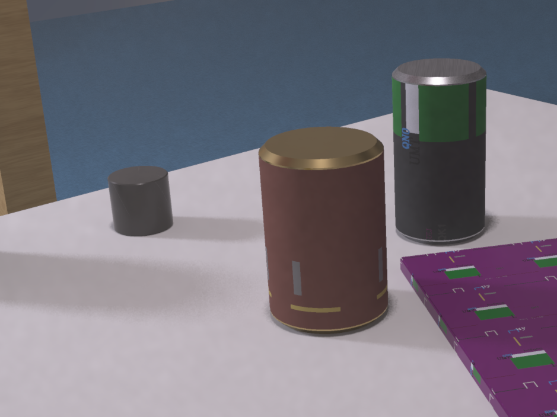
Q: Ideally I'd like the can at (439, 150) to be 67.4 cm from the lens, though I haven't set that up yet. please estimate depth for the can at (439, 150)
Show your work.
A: Real size ≈ 6.4 cm
Edge pixels: (394, 151), (485, 151)
Size in the image = 485 − 394 = 91 px
Focal length ≈ 1080 px
Depth = focal length × real size ÷ size in the image = 1080 × 6.4 ÷ 91 = 76.0 cm
